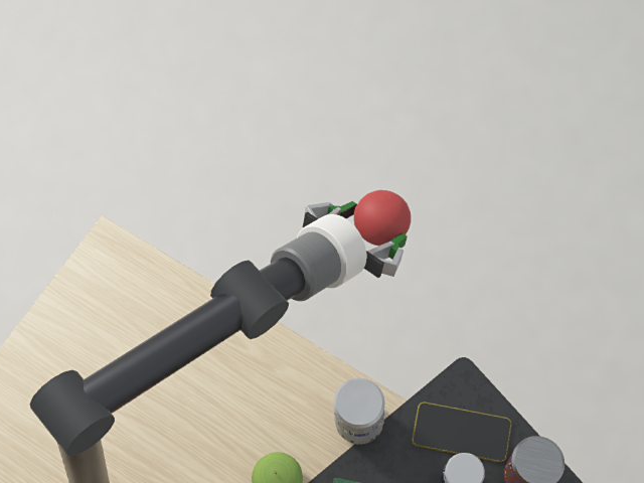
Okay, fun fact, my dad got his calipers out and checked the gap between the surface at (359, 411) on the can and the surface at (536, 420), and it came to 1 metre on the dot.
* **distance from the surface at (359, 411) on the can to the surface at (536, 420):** 1 metre
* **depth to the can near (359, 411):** 1.77 metres
